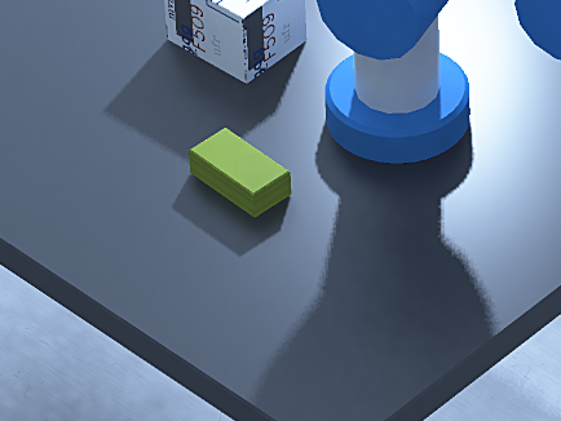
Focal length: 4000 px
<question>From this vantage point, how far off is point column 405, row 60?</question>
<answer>The depth is 3.12m.</answer>
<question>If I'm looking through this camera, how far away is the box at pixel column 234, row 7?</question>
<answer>Approximately 3.21m.</answer>
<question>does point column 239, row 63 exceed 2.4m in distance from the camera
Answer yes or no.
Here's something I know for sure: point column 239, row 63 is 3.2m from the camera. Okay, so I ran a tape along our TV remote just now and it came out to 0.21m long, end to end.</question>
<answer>Yes</answer>
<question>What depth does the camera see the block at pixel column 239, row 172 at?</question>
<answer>That's 3.09m.</answer>
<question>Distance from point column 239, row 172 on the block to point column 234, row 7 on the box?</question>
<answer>It comes to 0.16m.</answer>
